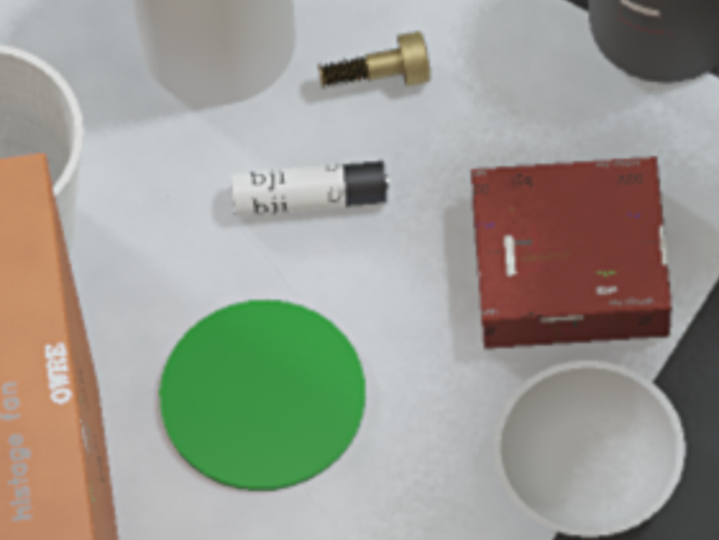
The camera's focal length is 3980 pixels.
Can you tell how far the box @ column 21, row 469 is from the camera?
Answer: 5 ft.
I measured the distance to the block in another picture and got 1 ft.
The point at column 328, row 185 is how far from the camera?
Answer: 5 ft.
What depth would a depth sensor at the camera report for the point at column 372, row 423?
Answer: 5 ft.
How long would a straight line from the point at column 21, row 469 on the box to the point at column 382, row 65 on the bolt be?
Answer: 1 ft.
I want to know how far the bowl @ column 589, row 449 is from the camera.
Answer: 5 ft.
